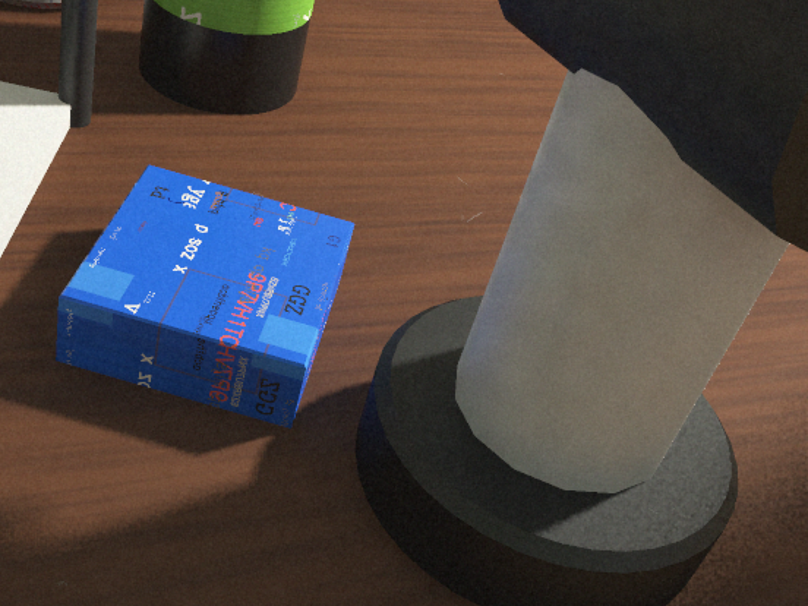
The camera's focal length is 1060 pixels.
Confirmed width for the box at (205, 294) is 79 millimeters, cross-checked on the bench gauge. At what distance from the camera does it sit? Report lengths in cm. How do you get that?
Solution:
True size ≈ 7.9 cm (as stated)
Edges: (87, 258), (323, 326)
Size in pixels = √((323 - 87)² + (326 - 258)²) = 246 px
Depth = focal length · true size / size in pixels = 1060 · 7.9 / 246 = 34.0 cm
